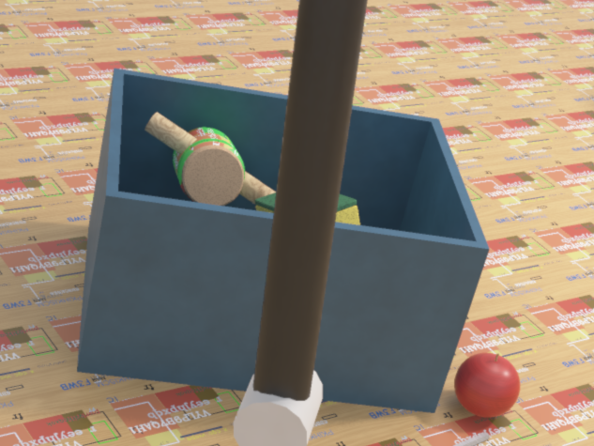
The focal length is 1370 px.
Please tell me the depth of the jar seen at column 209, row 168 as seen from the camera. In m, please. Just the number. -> 1.53
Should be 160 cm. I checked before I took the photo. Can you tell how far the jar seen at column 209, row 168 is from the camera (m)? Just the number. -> 1.6
